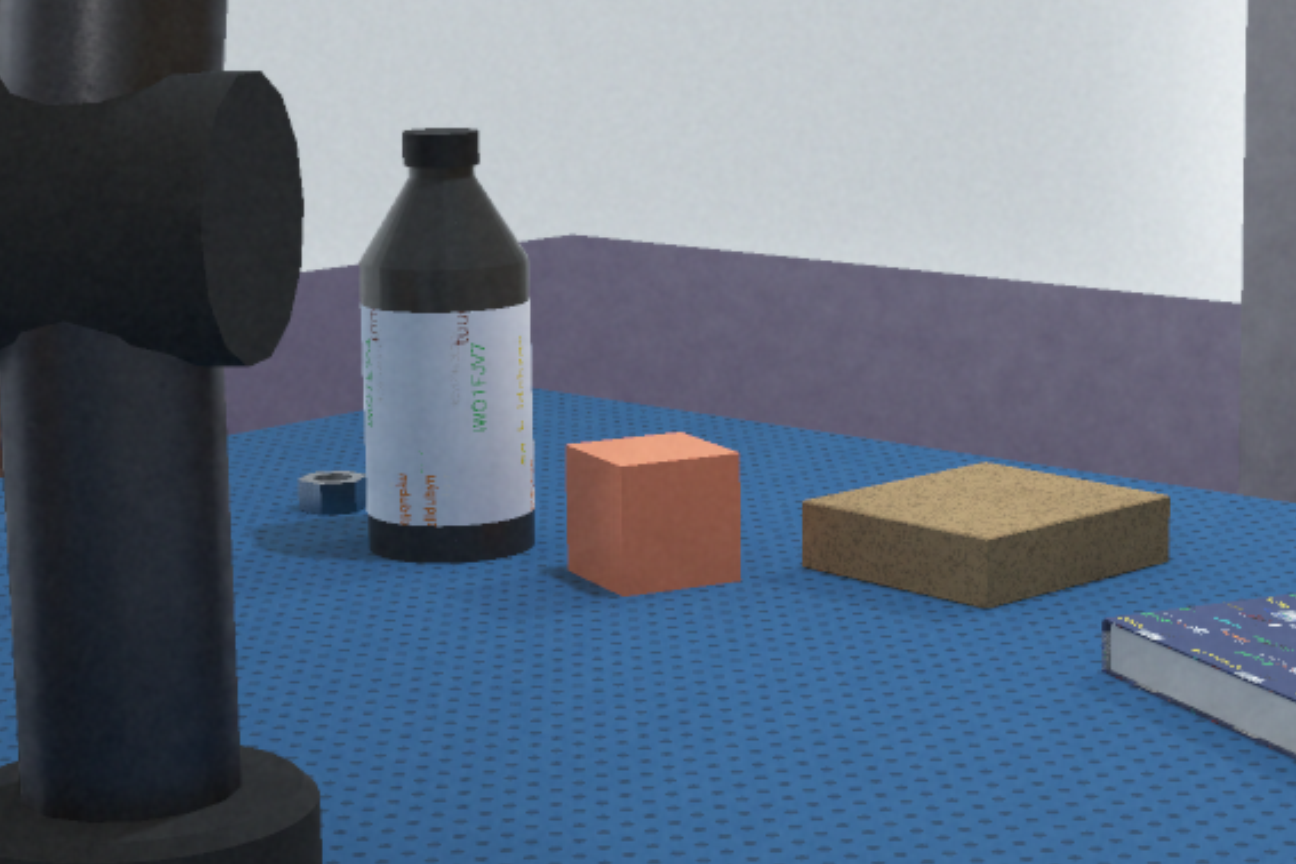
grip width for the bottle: 65 mm.
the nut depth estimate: 1280 mm.
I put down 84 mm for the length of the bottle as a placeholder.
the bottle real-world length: 169 mm.
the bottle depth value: 1178 mm.
